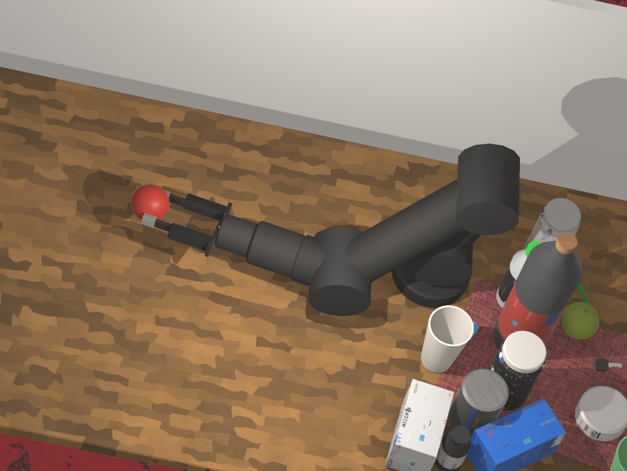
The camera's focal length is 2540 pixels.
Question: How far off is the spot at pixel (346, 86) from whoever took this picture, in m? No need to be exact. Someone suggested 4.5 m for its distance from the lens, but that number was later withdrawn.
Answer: Approx. 4.3 m

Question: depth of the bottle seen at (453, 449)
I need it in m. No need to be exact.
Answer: Approx. 3.9 m

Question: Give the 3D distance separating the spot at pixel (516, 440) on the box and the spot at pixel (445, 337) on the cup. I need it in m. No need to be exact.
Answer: Approx. 0.2 m

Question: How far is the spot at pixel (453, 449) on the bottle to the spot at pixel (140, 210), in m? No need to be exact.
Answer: Approx. 0.6 m

